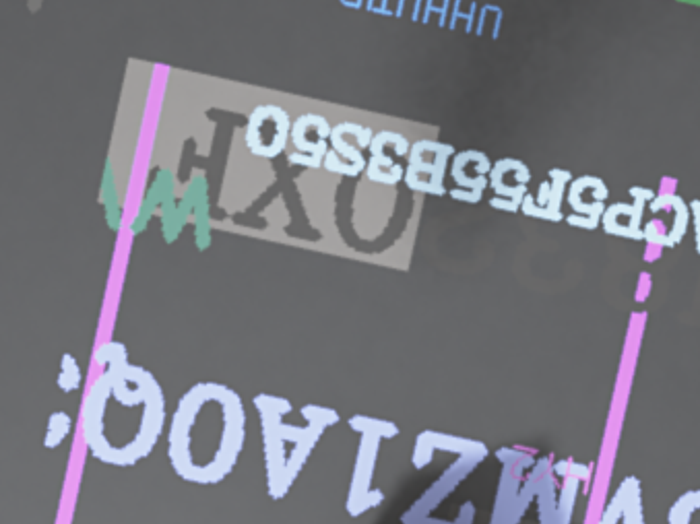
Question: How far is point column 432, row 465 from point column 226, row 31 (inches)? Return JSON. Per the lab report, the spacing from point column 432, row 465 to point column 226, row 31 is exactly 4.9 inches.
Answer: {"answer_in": 4.9}

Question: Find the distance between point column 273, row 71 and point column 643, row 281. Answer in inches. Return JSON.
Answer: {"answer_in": 4.3}

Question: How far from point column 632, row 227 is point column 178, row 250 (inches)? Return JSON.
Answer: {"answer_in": 4.7}

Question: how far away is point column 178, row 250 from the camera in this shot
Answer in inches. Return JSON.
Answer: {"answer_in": 10.8}

